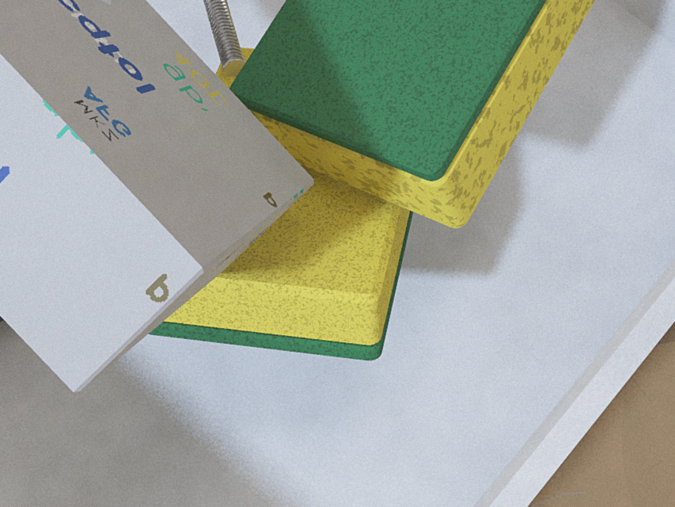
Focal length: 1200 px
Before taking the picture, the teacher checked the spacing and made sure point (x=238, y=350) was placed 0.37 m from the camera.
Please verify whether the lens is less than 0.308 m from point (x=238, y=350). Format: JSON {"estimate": false}
